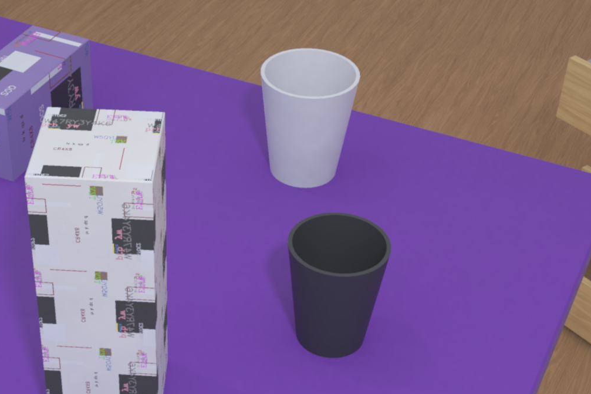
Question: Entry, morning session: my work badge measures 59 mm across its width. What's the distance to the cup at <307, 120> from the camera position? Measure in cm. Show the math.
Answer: Real span ≈ 6.9 cm
Edges: (264, 107), (346, 127)
Apparent span = sqrt((346 - 264)^2 + (127 - 107)^2) = 84 px
Focal length ≈ 1180 px
Depth = focal length * real span / apparent span = 1180 * 6.9 / 84 = 96.9 cm
